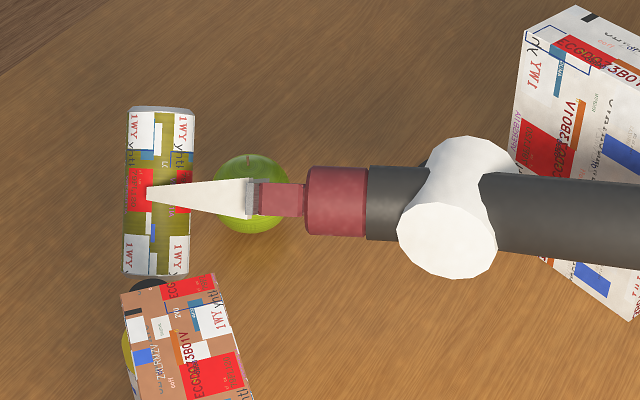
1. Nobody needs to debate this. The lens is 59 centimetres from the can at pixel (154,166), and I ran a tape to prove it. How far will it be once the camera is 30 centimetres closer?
29 centimetres
